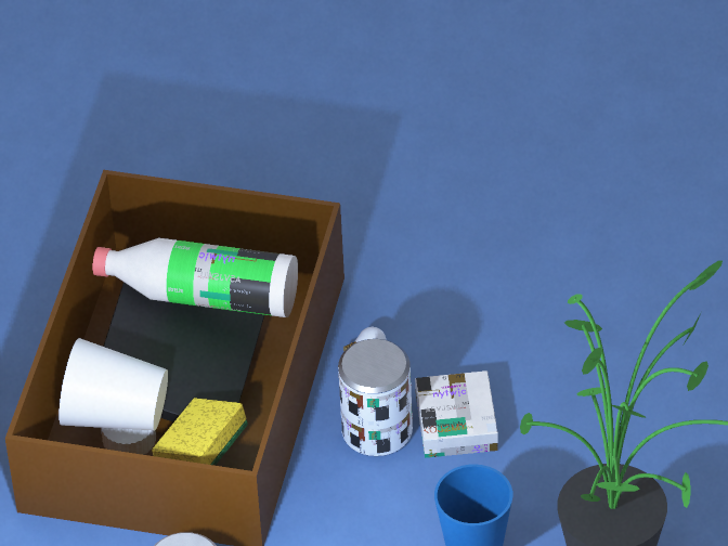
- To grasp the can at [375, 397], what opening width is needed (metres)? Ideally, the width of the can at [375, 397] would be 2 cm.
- 0.07 meters
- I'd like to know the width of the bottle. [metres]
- 0.06 meters
